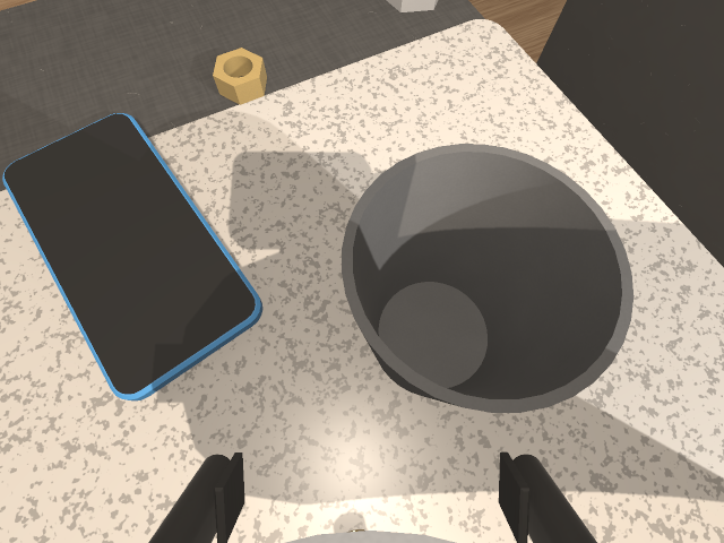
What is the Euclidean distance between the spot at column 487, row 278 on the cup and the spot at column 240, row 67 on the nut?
Roughly 18.6 centimetres
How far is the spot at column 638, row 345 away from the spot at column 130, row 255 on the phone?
Roughly 23.7 centimetres
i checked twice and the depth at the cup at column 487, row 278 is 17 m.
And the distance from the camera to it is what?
It looks closer to 17.4 centimetres, so I'd double-check that 17 m.
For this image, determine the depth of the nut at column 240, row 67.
Roughly 24.1 centimetres
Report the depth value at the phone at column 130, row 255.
Roughly 19.2 centimetres
